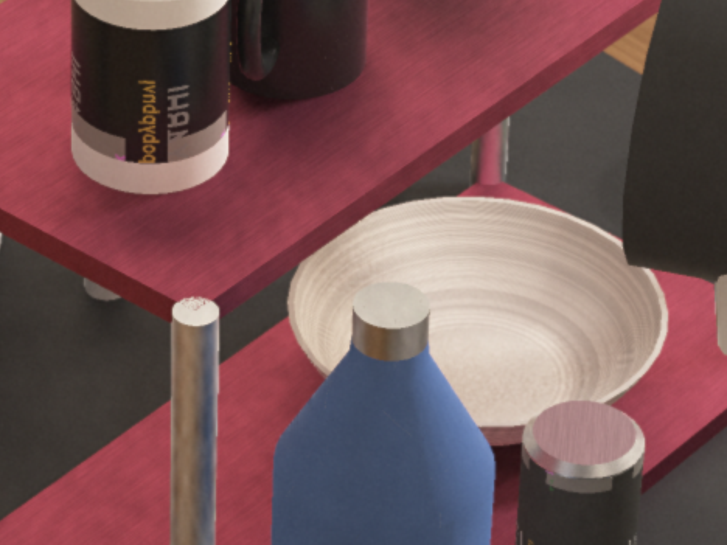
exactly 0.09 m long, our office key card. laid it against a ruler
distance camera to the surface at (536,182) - 2.39 m
